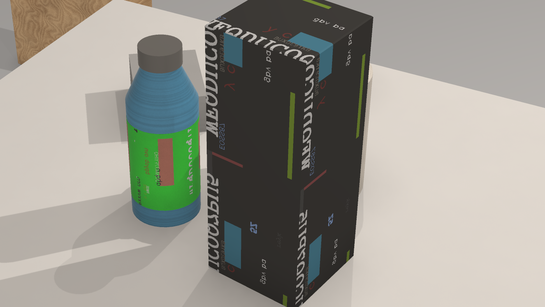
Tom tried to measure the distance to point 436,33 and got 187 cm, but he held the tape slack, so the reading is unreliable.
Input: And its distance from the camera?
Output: About 246 cm.
